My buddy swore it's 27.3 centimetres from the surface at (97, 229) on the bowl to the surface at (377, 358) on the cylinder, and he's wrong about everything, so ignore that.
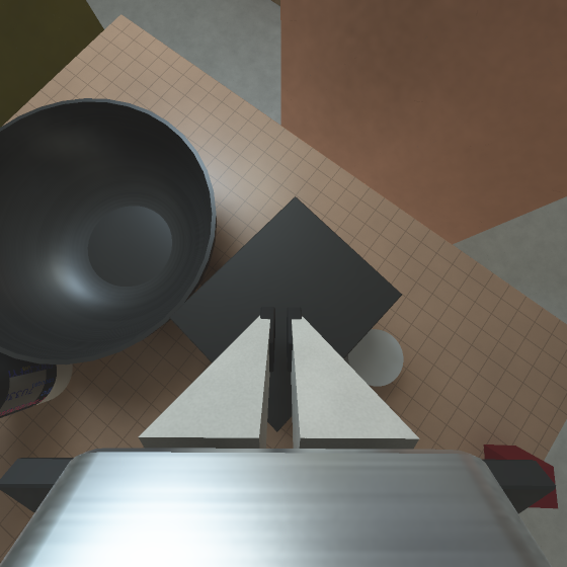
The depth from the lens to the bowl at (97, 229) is 22.5 centimetres.
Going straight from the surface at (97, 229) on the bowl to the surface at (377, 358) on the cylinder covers 28.3 centimetres.
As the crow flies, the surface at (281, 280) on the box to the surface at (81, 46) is 48.3 centimetres.
